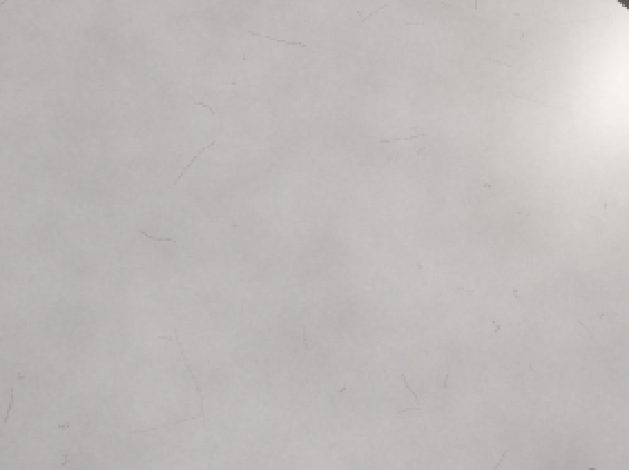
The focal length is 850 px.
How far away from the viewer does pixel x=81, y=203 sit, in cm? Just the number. 22.7
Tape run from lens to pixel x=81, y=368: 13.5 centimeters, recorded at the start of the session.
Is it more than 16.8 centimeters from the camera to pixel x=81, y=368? No.
